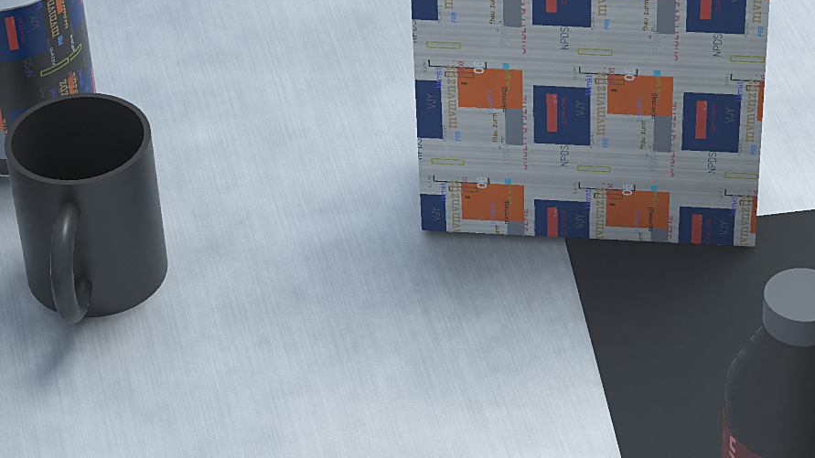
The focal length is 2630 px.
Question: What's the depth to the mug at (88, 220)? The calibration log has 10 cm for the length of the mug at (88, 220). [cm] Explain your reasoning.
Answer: Physical size ≈ 10.0 cm (given)
Edges: (69, 94), (108, 314)
Size in the image = √((108 − 69)² + (314 − 94)²) = 223 px
Distance from the camera = focal length × physical size ÷ size in the image = 2630 × 10.0 ÷ 223 = 117.9 cm
